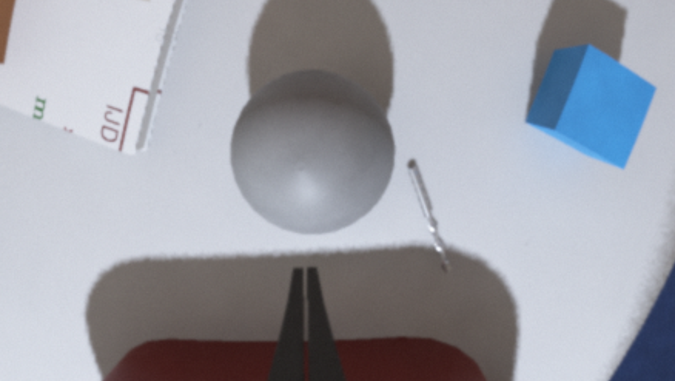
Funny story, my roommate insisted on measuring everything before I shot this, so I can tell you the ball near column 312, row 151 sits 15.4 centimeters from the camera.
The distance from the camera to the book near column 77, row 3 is 19.6 centimeters.
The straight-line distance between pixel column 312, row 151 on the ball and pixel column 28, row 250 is 21.7 centimeters.
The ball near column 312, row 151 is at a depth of 15.4 centimeters.
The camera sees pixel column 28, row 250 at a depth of 24.8 centimeters.
